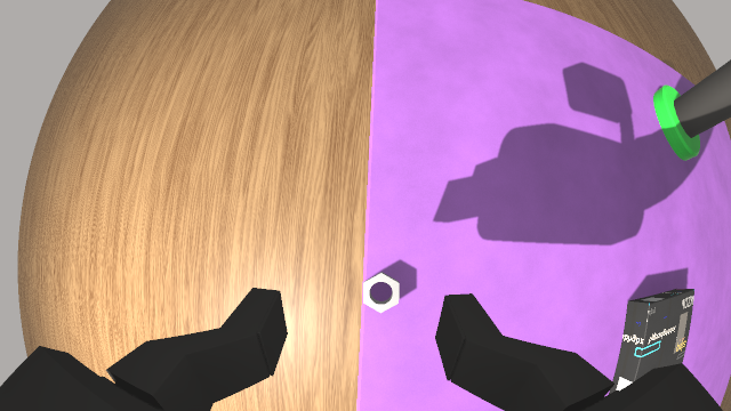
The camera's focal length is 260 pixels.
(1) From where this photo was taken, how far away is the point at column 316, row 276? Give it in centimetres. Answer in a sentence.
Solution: Measured from the camera, the point at column 316, row 276 is 79.6 cm away.
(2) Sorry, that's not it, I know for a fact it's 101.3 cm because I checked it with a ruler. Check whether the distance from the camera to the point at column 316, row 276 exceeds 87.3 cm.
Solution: Yes.
